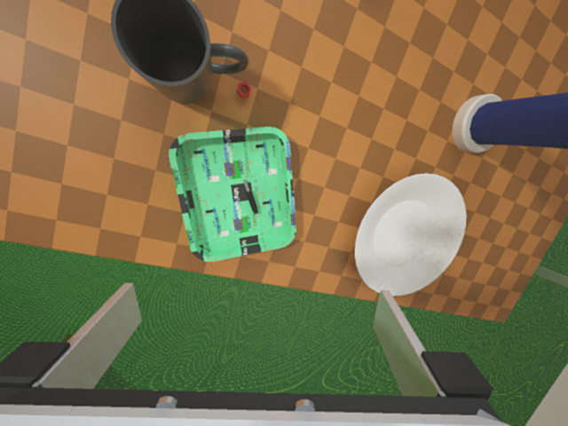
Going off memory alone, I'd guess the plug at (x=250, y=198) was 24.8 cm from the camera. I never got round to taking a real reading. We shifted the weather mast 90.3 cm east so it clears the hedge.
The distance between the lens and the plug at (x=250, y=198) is 33 cm.
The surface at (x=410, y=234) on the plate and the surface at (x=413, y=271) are 7.5 cm apart.
